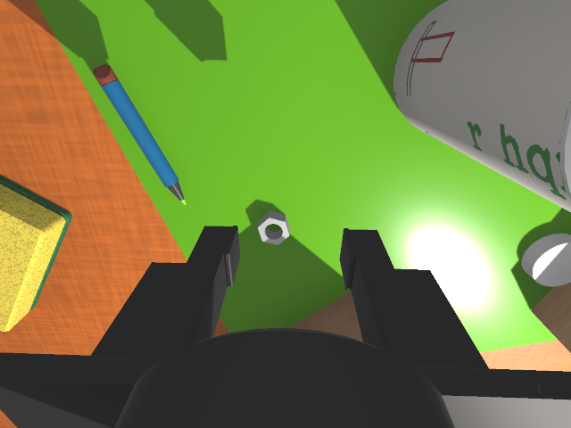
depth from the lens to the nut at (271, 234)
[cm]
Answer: approximately 20.3 cm
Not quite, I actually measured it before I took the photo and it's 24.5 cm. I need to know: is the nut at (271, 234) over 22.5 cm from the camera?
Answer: yes
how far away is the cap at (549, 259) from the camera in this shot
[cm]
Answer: approximately 23.8 cm
